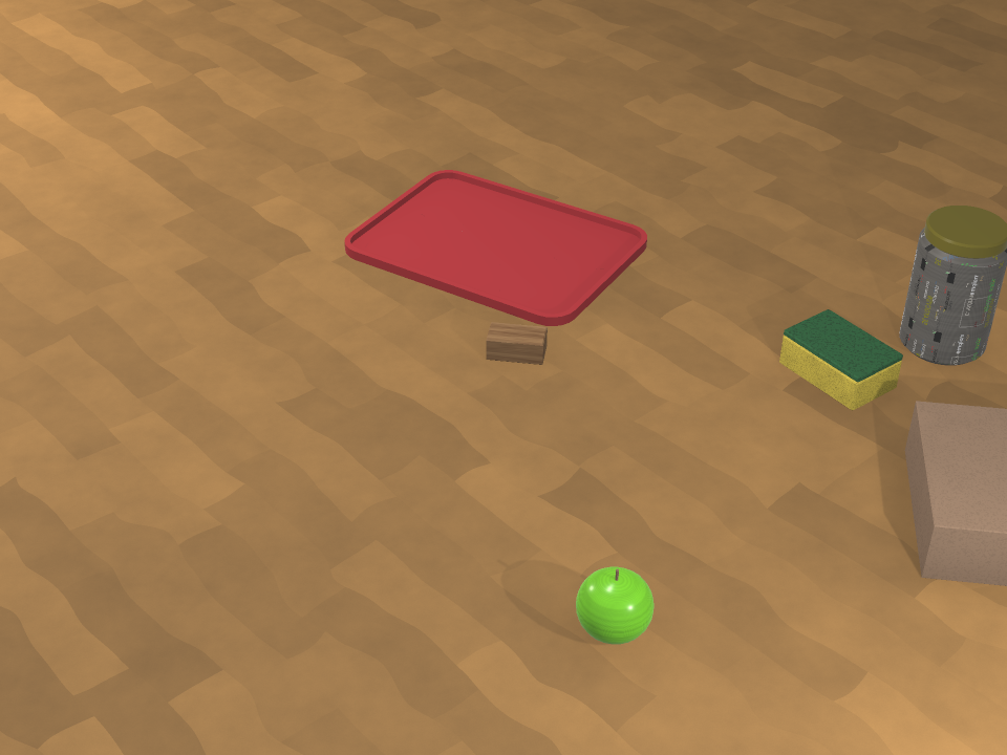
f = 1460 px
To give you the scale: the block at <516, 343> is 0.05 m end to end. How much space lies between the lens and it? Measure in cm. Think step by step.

True size = 5.0 cm (from the question)
Edge pixels: (486, 340), (545, 346)
Size in the image = √((545 − 486)² + (346 − 340)²) = 59 px
Depth = focal length × true size ÷ size in the image = 1460 × 5.0 ÷ 59 = 123.7 cm
